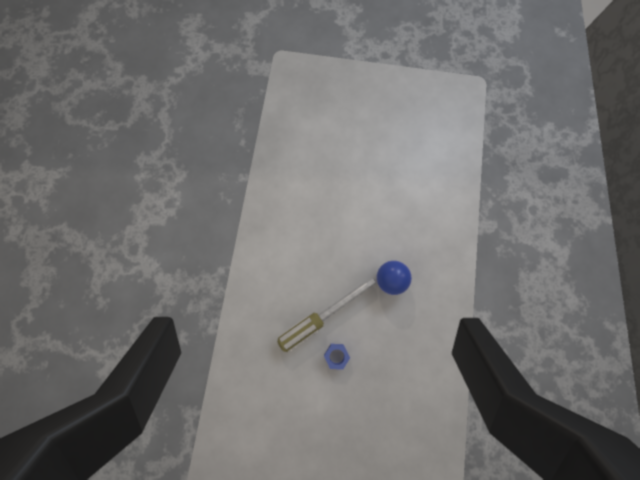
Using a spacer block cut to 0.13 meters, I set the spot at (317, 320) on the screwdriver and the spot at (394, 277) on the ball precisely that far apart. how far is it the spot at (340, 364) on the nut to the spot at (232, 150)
About 0.395 meters

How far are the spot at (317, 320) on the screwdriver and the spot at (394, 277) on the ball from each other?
0.13 meters

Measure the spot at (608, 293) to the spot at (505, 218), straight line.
About 0.195 meters

